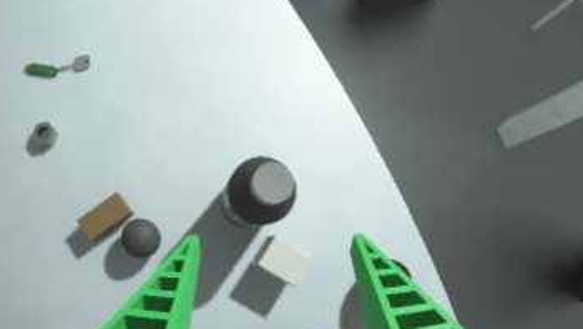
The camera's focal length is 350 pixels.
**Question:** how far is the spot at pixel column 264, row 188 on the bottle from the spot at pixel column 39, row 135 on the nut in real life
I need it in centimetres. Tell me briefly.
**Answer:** ~27 cm

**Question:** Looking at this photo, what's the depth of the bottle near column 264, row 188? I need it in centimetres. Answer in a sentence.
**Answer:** The camera is 24.6 cm from the bottle near column 264, row 188.

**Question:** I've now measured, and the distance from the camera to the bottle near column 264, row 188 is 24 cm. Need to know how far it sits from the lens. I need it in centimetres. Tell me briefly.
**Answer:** 24 cm from the camera.

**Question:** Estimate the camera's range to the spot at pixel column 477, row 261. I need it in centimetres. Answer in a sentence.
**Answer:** The depth is 149.7 cm.

